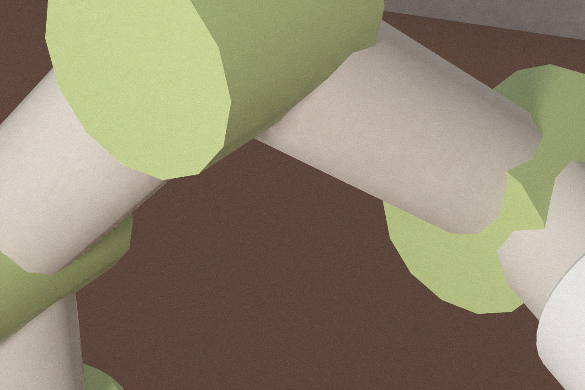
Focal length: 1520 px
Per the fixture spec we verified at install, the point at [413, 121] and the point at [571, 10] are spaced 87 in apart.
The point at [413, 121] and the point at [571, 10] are 87 in apart.
